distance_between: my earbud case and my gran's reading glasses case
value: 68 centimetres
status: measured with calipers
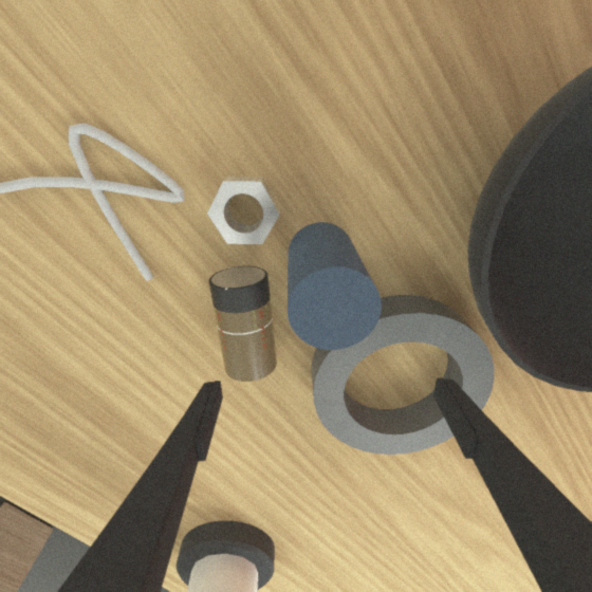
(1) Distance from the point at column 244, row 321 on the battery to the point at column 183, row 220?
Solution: 6.7 centimetres
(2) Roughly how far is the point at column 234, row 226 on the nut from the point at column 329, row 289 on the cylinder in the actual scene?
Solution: 7.4 centimetres
